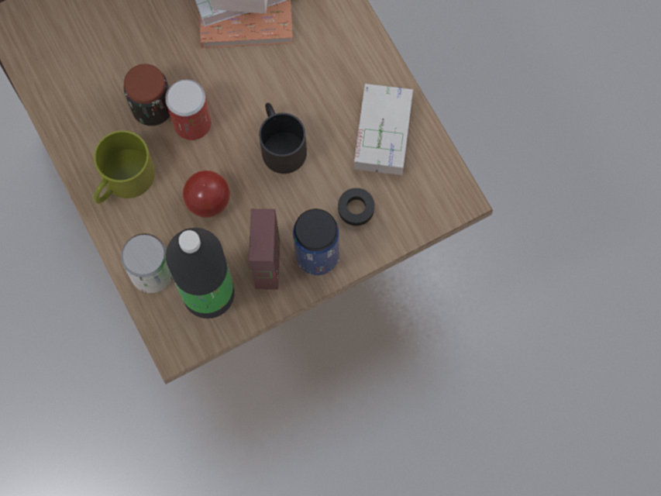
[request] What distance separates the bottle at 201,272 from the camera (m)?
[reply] 2.11
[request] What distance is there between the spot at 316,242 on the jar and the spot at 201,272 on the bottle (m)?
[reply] 0.21
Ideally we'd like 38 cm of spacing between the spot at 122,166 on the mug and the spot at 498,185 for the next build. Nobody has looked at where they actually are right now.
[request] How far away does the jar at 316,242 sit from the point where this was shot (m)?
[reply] 2.23
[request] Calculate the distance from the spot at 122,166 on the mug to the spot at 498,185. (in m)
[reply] 0.97
